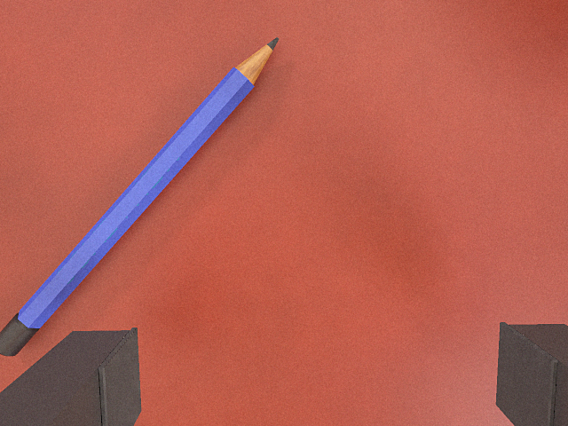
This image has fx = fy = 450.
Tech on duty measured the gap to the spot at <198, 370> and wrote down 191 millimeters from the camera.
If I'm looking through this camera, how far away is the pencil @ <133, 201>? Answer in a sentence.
The camera is 174 millimeters from the pencil @ <133, 201>.
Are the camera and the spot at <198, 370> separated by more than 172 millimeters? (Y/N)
Y.
